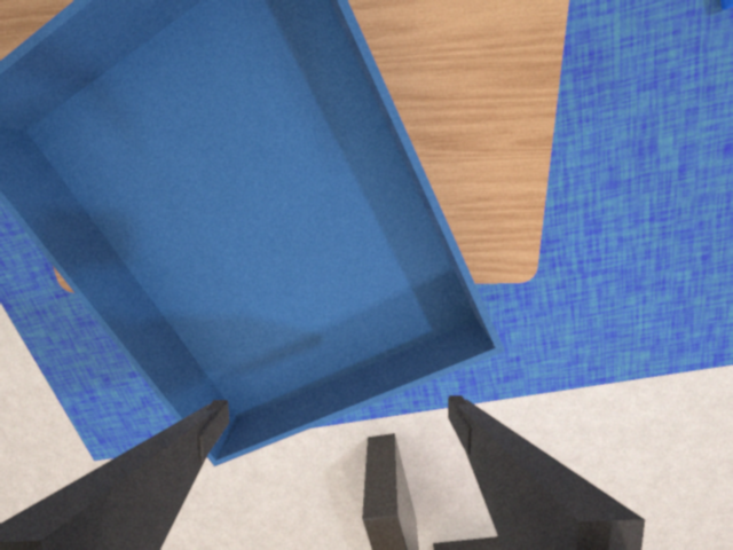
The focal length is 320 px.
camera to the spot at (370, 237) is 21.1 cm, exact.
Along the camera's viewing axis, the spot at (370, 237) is 21.1 cm out.
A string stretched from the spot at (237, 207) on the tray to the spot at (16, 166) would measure 12.6 cm.
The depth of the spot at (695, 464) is 136 cm.
